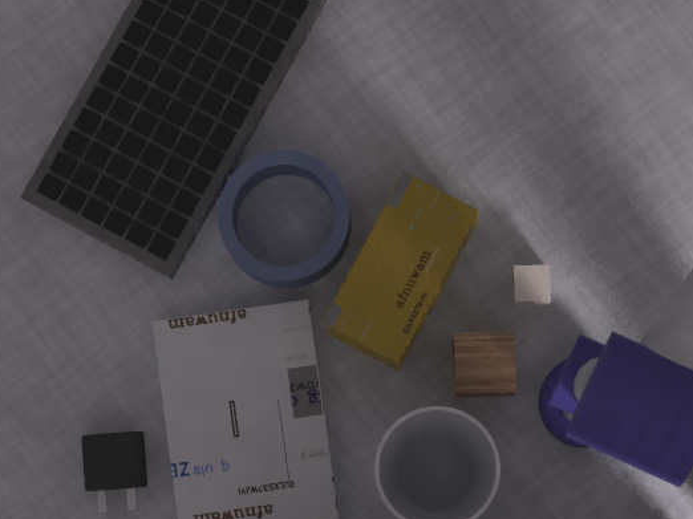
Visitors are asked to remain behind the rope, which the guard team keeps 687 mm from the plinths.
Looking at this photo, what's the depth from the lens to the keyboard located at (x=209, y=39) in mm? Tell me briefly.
Maybe 1741 mm.
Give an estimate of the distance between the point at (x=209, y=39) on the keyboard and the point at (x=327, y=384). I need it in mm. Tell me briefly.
It's about 276 mm.
